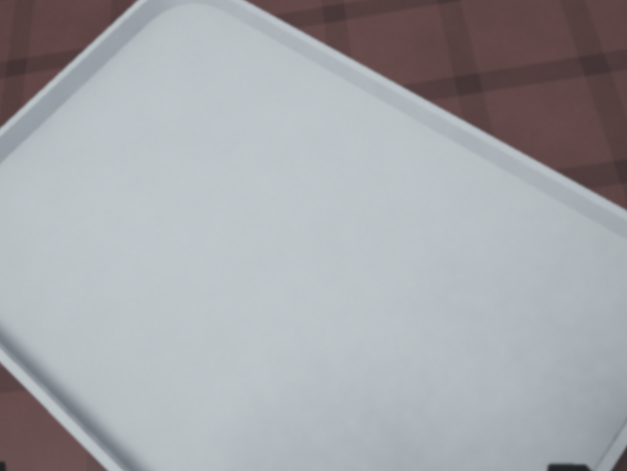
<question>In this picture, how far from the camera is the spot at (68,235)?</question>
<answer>25.9 cm</answer>
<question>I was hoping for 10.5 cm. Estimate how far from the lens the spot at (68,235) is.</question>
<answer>25.9 cm</answer>
